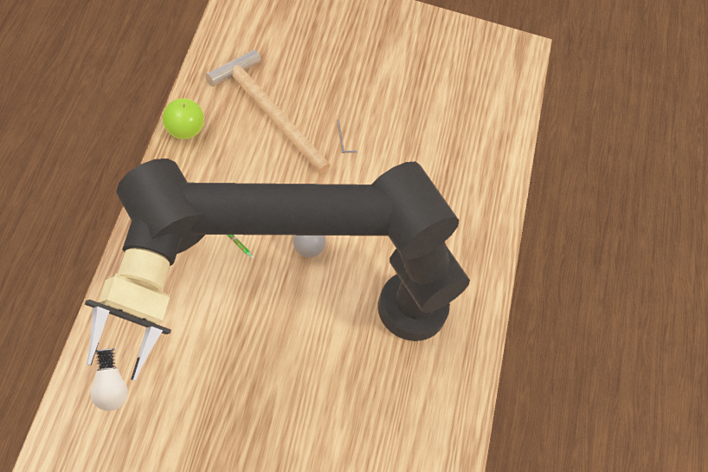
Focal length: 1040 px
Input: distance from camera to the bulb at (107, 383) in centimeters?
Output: 130
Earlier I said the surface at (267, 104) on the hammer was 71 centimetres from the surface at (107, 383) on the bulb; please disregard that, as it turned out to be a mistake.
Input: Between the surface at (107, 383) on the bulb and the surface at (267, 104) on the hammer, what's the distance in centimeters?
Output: 77
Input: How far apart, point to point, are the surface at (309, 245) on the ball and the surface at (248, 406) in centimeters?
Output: 29
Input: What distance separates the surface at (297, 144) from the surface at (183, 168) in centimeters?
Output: 21
